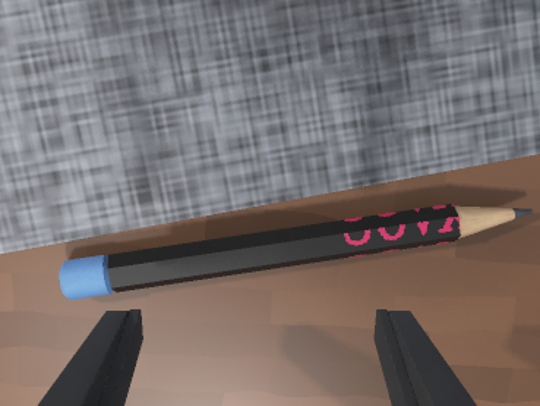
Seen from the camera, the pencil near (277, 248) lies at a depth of 15.2 centimeters.
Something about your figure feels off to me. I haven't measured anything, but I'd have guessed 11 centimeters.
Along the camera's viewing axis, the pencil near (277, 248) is 15.2 centimeters out.
